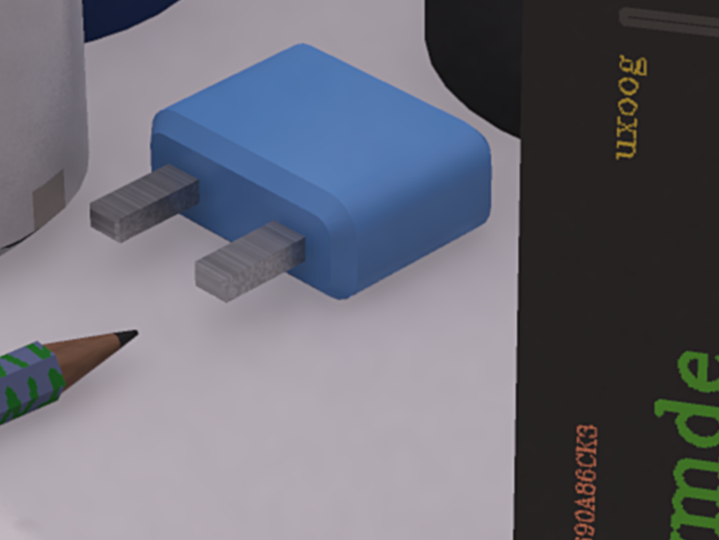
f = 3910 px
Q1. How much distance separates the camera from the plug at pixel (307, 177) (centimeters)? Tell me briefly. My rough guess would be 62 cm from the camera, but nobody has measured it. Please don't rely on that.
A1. Approximately 54.8 cm.

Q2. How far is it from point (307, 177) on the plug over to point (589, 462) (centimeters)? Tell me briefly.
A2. I'd say 16.7 cm.

